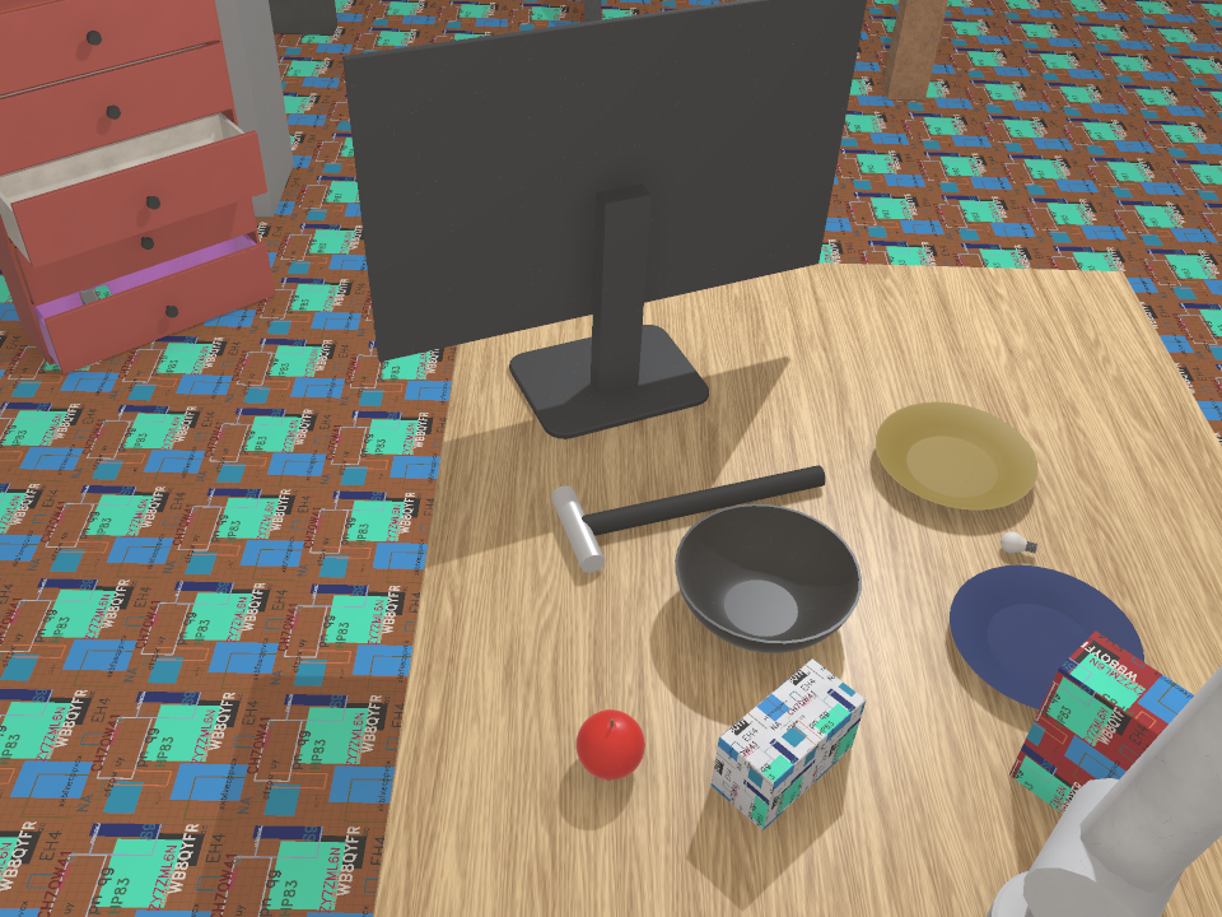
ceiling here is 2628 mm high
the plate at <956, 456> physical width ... 186 mm.
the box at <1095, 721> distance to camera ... 1008 mm.
